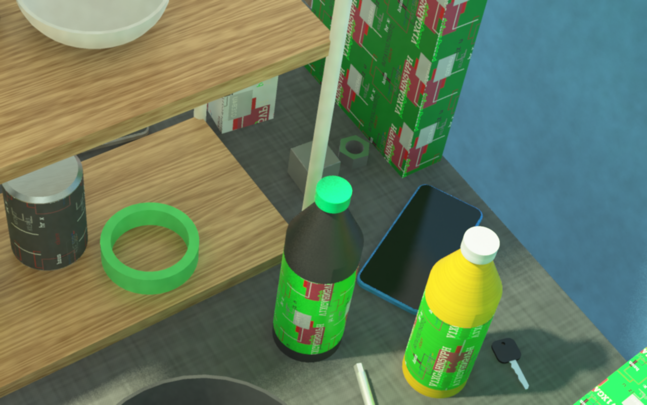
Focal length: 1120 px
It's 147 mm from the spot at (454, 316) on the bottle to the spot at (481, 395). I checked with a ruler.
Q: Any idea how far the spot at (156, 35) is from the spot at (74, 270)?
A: 295 mm
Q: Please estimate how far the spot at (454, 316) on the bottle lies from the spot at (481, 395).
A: 147 mm
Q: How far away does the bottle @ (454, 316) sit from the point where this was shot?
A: 975 mm
